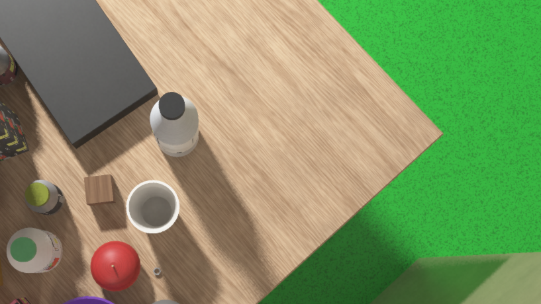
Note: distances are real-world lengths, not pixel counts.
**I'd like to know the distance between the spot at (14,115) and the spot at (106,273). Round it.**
10 inches

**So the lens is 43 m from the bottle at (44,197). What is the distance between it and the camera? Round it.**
I think there's been a mix-up: it looks like 43 inches, not 43 m.

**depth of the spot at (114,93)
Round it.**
46 inches

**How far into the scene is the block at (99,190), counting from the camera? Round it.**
45 inches

